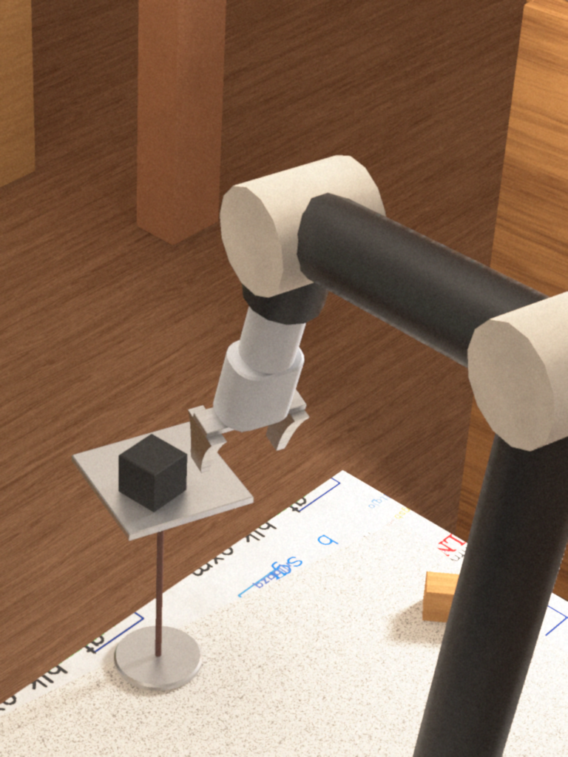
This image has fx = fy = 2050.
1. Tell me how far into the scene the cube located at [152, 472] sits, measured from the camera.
176 centimetres
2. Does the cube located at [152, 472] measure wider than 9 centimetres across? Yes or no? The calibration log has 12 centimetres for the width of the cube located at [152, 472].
yes
